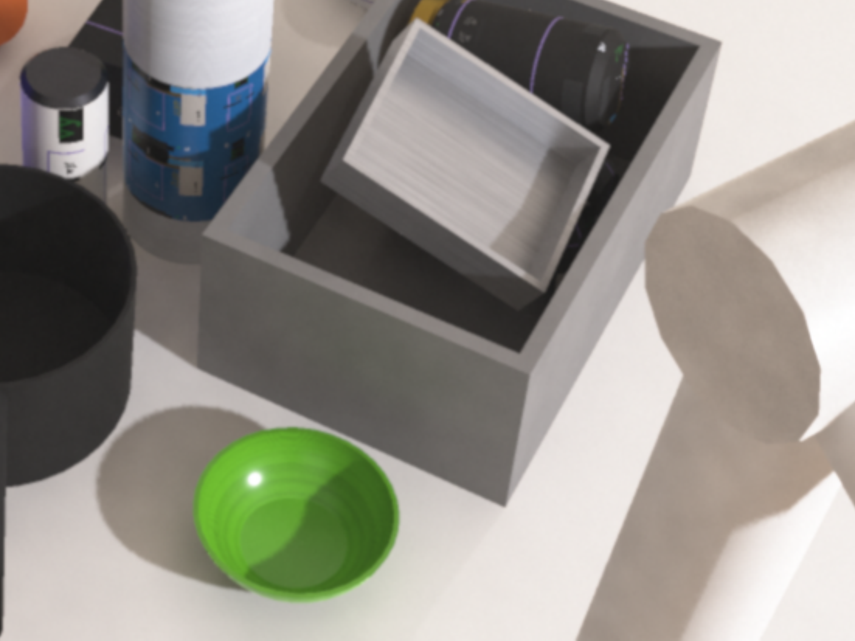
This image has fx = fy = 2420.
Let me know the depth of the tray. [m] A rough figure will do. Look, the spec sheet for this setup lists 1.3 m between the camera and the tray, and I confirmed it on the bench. Measured from the camera, the tray is 1.3 m away.
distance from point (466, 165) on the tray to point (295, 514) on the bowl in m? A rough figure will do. The 3D distance between point (466, 165) on the tray and point (295, 514) on the bowl comes to 0.2 m.
